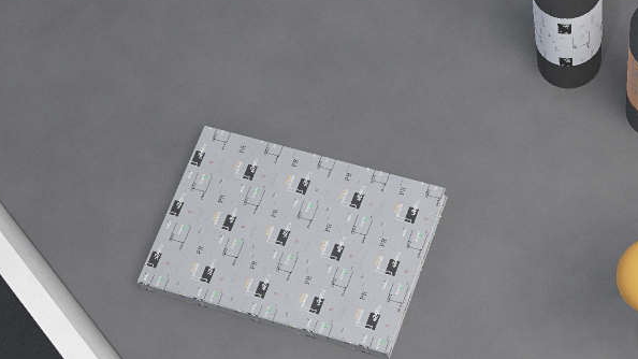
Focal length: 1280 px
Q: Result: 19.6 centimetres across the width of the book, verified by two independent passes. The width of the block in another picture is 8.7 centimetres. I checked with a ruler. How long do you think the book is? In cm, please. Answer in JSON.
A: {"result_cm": 28.7}
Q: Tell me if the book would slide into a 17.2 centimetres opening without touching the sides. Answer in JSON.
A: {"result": false}
